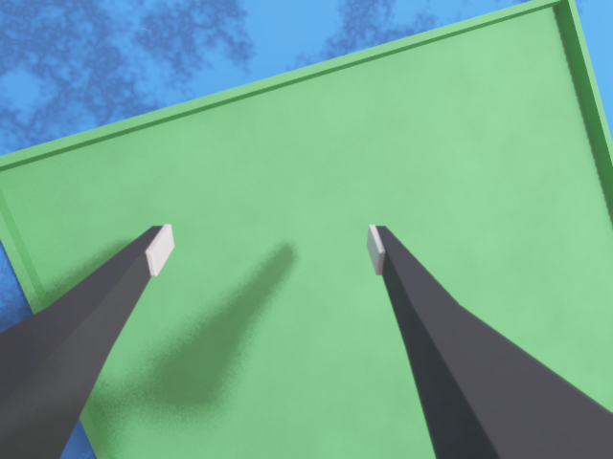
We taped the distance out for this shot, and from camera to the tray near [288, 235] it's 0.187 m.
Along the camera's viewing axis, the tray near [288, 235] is 0.187 m out.
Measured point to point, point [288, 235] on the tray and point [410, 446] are 0.131 m apart.
